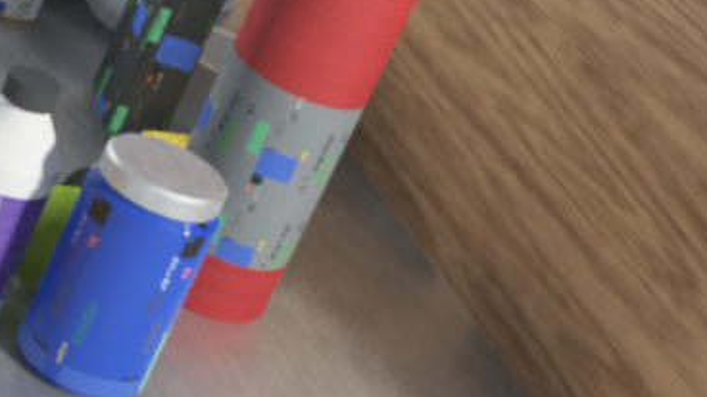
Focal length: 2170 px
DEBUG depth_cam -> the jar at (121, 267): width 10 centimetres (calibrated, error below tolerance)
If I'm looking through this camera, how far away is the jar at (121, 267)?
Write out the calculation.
Physical size ~ 10.0 cm (your figure)
Edges: (59, 240), (184, 296)
Apparent size = sqrt((184 - 59)**2 + (296 - 240)**2) = 137 px
Distance = focal length * physical size / apparent size = 2170 * 10.0 / 137 = 158.4 cm
